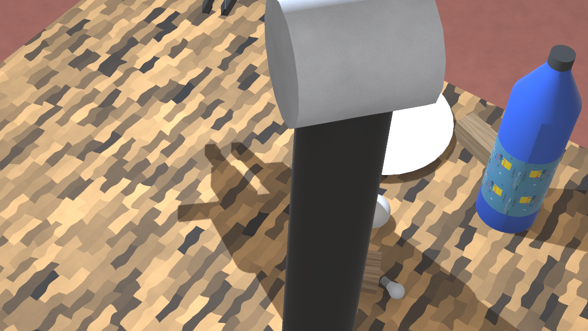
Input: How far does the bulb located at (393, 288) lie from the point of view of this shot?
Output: Approximately 48.2 inches.
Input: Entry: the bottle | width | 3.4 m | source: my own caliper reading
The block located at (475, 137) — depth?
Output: About 54.2 inches from the camera.
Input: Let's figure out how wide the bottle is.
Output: About 3.4 inches, going by the photo. Is 3.4 m a typo?
